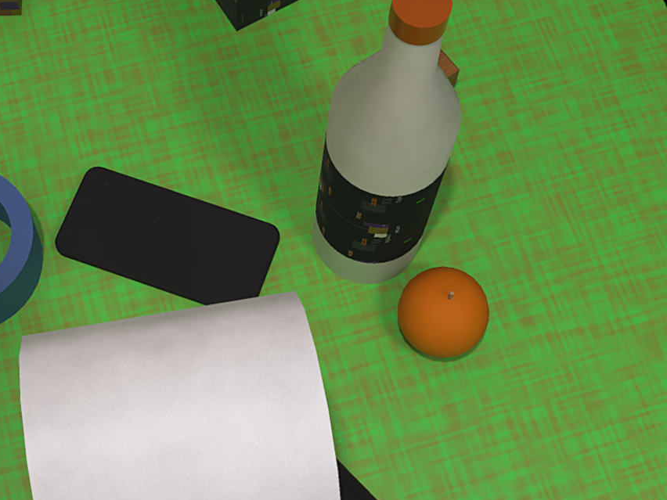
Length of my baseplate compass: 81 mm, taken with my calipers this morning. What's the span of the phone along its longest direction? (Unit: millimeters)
Around 147 mm.
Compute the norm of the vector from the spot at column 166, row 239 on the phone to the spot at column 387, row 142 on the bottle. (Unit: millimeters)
Around 237 mm.
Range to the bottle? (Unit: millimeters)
Around 712 mm.
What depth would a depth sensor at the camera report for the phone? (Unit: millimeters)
Around 896 mm.
